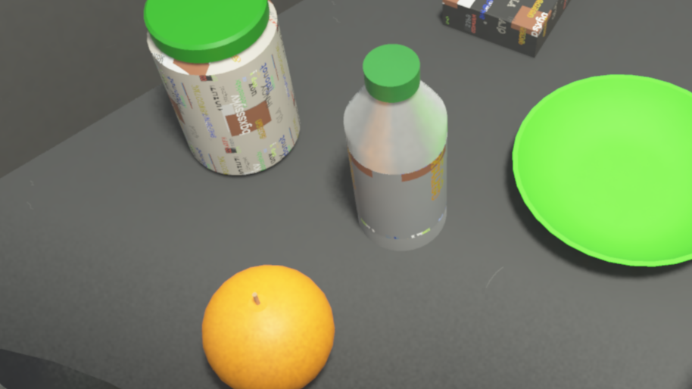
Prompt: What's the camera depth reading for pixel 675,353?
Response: Around 495 millimetres

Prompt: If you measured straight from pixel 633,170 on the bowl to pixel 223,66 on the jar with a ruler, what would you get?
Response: Around 277 millimetres

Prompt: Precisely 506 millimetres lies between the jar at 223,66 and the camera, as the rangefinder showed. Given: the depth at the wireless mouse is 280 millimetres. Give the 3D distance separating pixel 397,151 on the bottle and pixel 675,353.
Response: Around 205 millimetres

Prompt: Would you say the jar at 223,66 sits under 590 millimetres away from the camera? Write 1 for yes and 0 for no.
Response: 1

